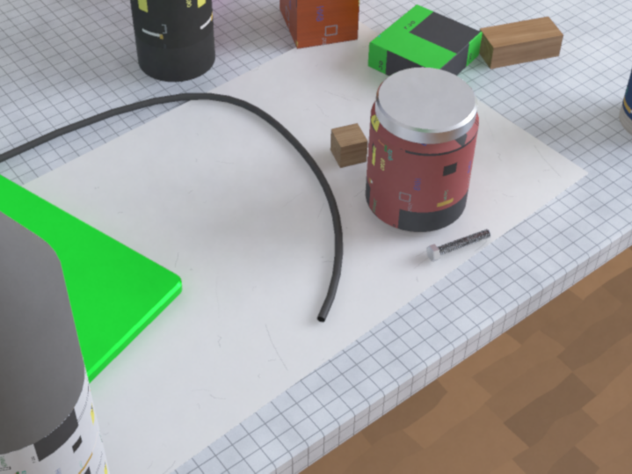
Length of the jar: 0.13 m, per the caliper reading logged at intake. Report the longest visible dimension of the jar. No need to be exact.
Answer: 0.13 m
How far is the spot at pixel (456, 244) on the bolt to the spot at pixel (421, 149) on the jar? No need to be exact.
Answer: Around 0.09 m
